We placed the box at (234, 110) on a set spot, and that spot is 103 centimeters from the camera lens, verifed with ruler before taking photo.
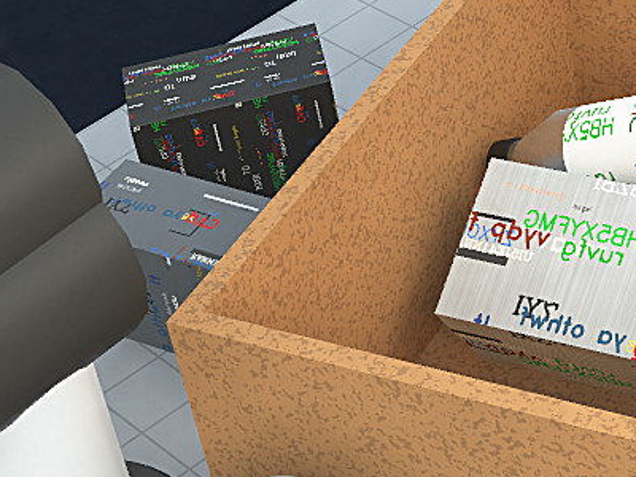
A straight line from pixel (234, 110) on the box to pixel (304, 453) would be 25 centimeters long.
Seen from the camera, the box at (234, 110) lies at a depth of 103 centimeters.
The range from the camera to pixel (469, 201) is 98 centimeters.
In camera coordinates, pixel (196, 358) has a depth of 82 centimeters.
